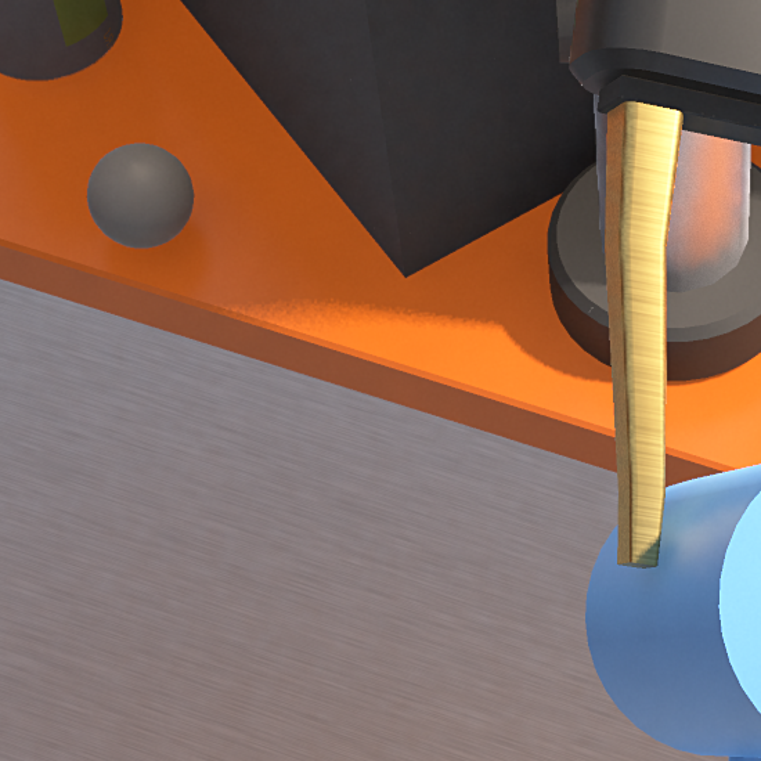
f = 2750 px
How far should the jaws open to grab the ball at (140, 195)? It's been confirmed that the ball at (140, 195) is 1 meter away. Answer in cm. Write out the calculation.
Depth ≈ 100.0 cm (as stated)
Edge pixels: (87, 196), (193, 196)
Span in pixels = 193 − 87 = 106 px
Physical span = depth × span in pixels / focal length = 100.0 × 106 / 2750 = 3.9 cm
